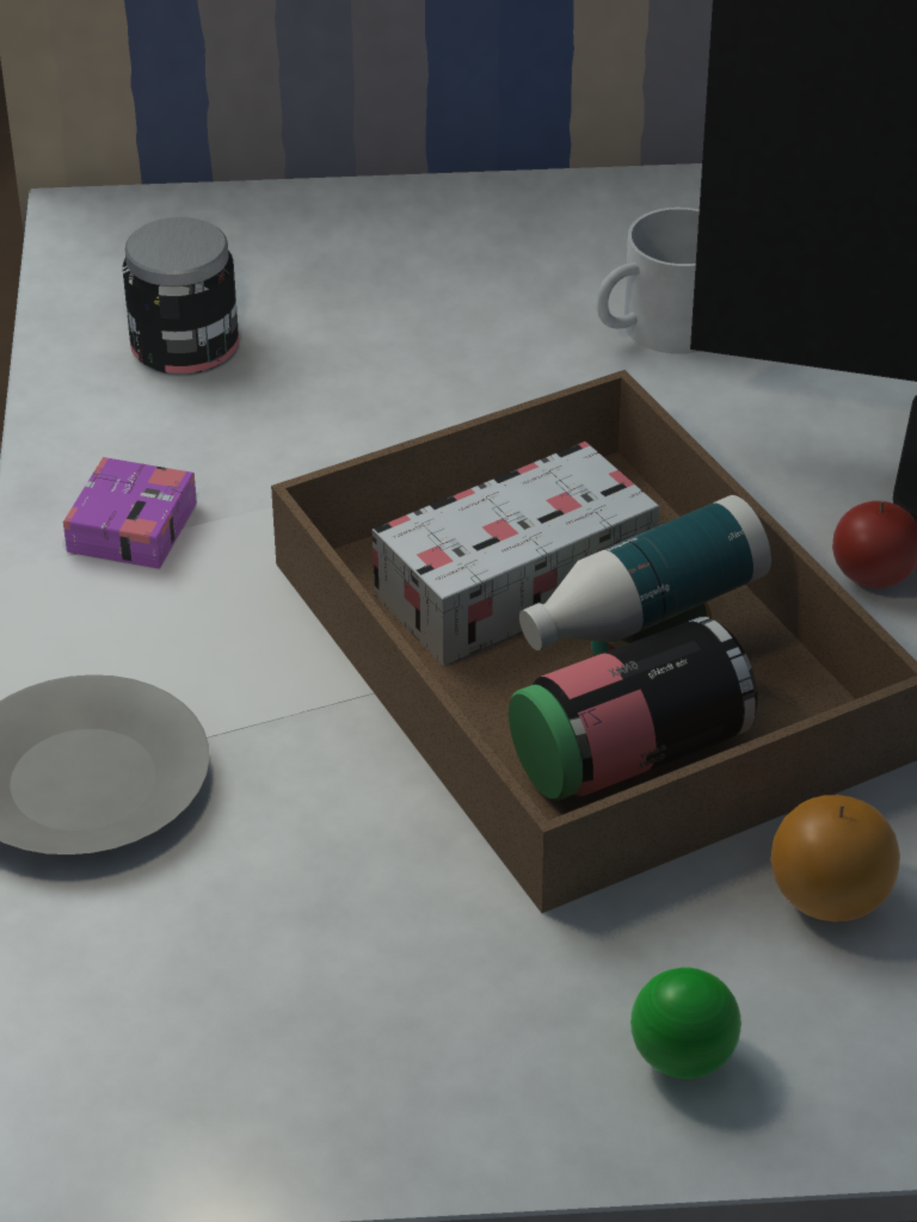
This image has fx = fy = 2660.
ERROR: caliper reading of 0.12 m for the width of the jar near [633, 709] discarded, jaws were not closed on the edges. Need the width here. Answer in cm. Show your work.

Distance from the camera ≈ 178.1 cm
Endpoints: (610, 650), (656, 767)
Size in pixels = √((656 − 610)² + (767 − 650)²) = 126 px
True size = distance from the camera × size in pixels / focal length = 178.1 × 126 / 2660 = 8.4 cm
